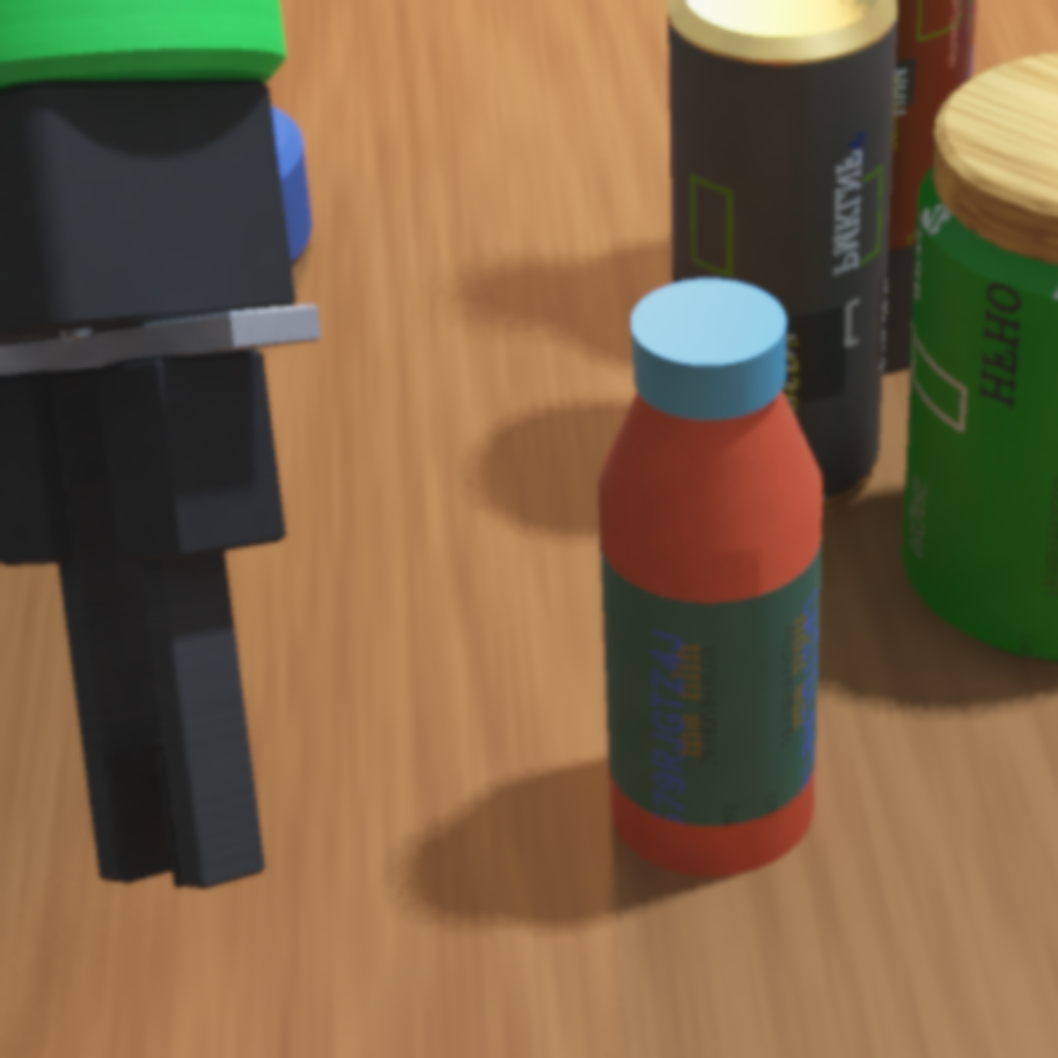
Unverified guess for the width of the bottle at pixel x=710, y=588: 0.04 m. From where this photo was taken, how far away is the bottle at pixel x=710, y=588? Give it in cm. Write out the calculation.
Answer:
True size ≈ 4.4 cm
Opposite edges: (602, 579), (818, 579)
Size in pixels = 818 − 602 = 216 px
Focal length ≈ 2770 px
Distance = focal length × true size / size in pixels = 2770 × 4.4 / 216 = 56.4 cm
